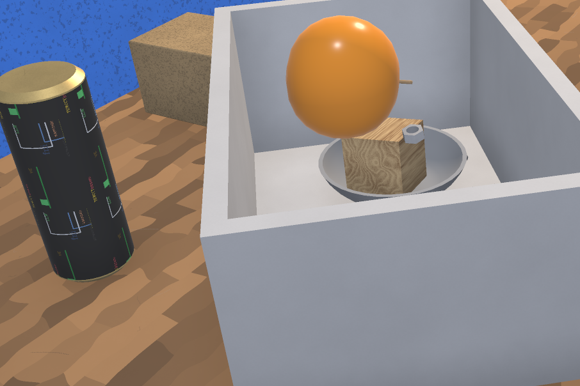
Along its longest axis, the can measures 5.5 inches.
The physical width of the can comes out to 2 inches.
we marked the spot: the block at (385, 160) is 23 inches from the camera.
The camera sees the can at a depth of 20.2 inches.
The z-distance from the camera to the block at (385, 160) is 23 inches.
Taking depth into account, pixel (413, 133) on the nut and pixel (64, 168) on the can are 9.2 inches apart.
